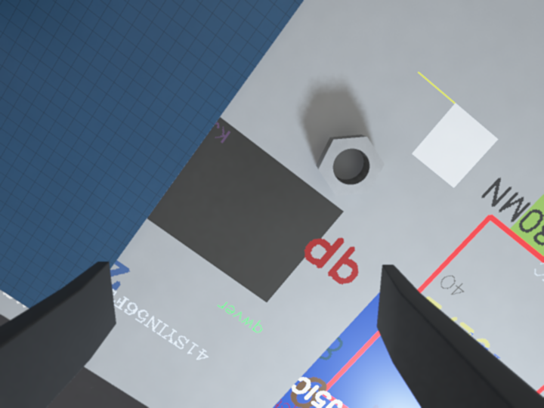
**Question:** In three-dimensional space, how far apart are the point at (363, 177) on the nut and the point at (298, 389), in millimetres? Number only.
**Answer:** 159

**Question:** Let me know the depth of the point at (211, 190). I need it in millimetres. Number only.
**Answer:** 238

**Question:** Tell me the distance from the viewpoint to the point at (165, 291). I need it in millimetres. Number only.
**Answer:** 256

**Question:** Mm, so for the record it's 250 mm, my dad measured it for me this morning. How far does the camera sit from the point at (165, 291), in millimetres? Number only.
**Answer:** 250

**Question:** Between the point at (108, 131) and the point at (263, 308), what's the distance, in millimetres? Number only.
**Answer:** 145

